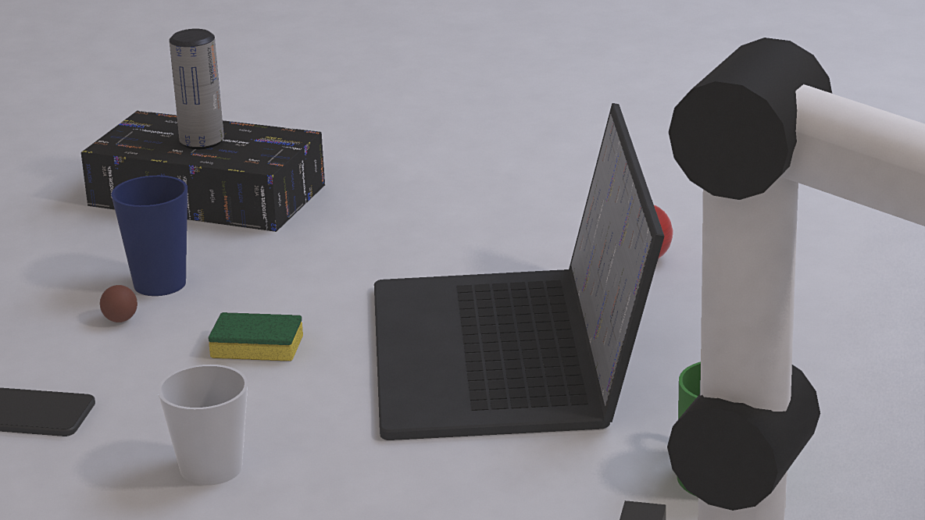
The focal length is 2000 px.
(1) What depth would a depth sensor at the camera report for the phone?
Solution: 1.95 m
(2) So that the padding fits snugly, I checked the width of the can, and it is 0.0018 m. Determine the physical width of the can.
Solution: I think there's been a mix-up: it looks like 0.05 m, not 0.0018 m.
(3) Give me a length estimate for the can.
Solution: 0.14 m
